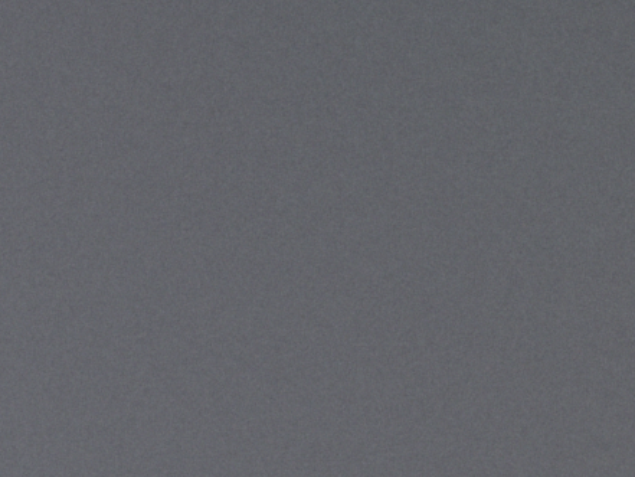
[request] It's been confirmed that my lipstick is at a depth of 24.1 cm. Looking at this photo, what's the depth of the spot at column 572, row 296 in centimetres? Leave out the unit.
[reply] 35.3
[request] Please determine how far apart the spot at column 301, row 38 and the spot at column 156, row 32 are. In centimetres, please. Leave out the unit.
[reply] 1.8
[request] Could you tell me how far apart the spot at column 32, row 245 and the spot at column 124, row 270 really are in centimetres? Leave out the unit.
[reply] 1.1
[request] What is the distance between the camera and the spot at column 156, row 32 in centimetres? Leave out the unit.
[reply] 37.8
